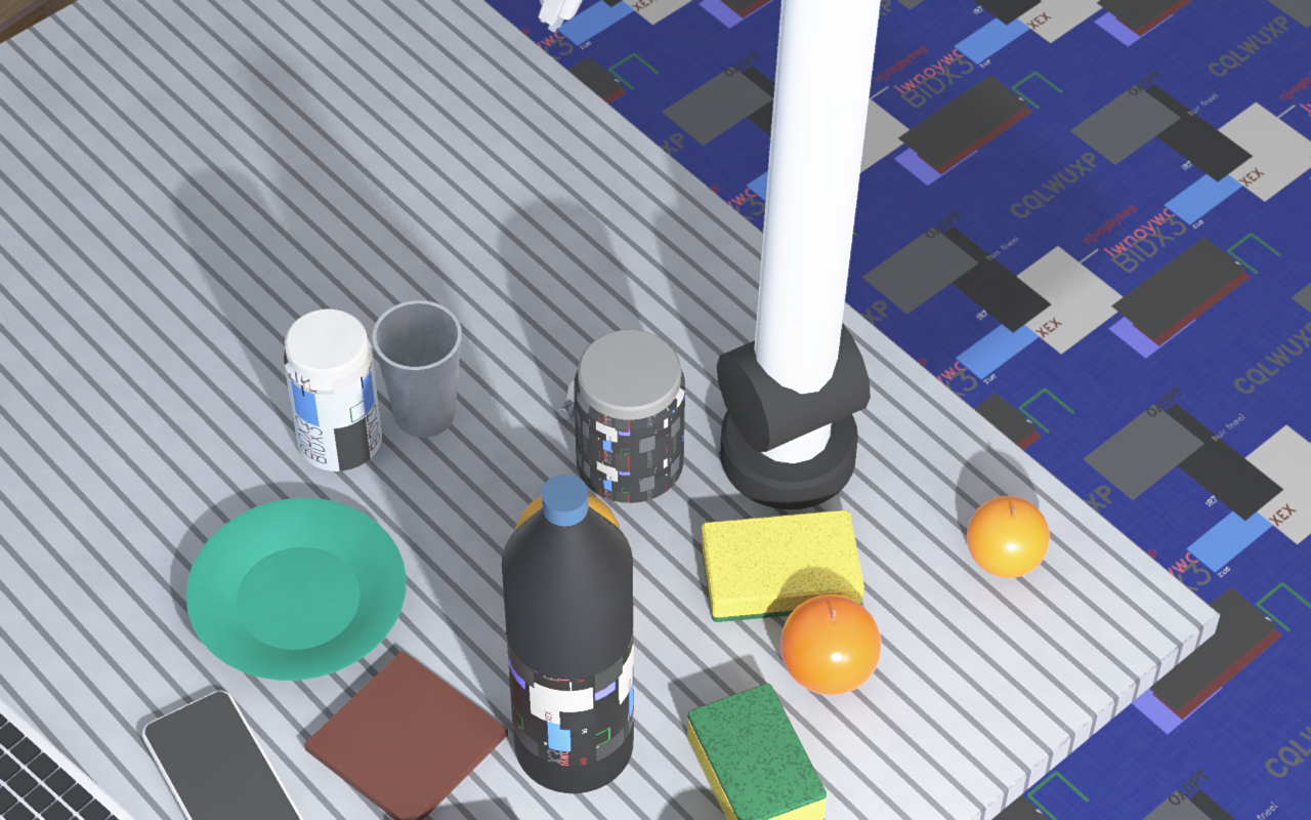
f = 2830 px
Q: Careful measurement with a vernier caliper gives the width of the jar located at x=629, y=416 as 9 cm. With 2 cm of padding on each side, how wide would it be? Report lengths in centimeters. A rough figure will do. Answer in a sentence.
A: That comes to 13 cm.
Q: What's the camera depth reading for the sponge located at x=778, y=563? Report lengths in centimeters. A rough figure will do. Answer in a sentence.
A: That's 232 cm.
